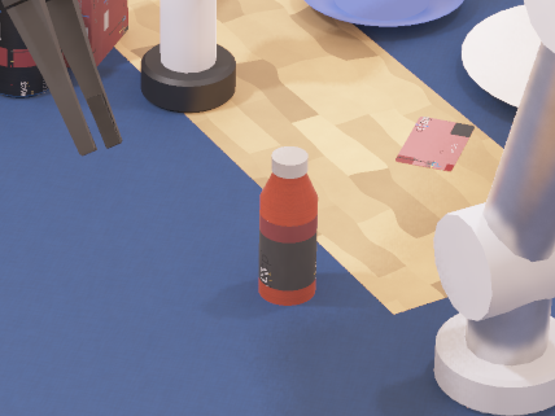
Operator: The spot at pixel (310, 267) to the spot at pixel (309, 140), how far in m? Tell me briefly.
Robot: Around 0.26 m.
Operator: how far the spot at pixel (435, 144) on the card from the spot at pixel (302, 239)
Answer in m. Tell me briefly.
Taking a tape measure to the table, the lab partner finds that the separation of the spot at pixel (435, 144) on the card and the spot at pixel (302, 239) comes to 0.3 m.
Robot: You said it's 0.3 m.
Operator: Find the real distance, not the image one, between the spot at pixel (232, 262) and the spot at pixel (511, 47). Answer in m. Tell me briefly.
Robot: I get 0.47 m.
